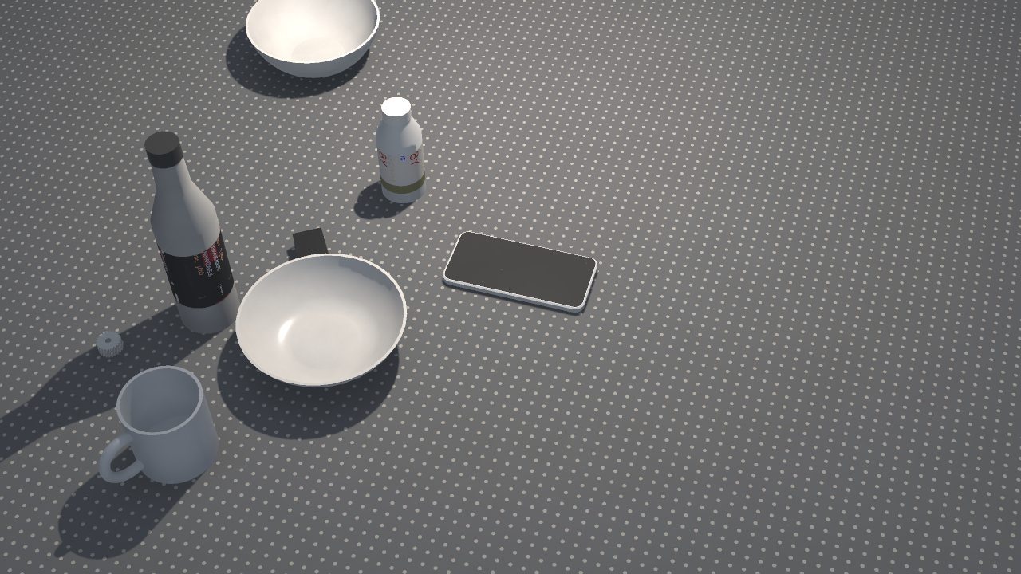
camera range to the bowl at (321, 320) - 128.6 centimeters.
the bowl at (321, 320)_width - 16.3 centimeters.
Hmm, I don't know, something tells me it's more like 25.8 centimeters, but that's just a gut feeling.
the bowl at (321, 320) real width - 16.3 centimeters.
